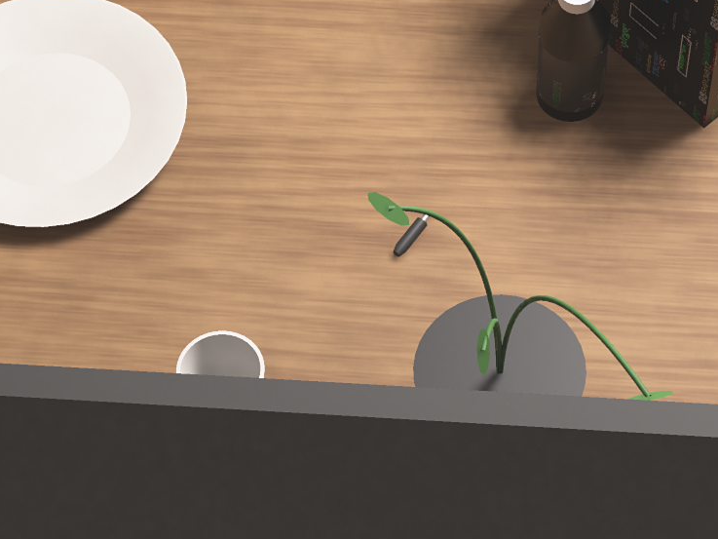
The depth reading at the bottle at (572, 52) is 6.6 feet.
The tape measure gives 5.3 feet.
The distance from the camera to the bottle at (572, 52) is 5.3 feet.
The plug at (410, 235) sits 5.4 feet from the camera.
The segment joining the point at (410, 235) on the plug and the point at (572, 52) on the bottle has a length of 0.5 feet.
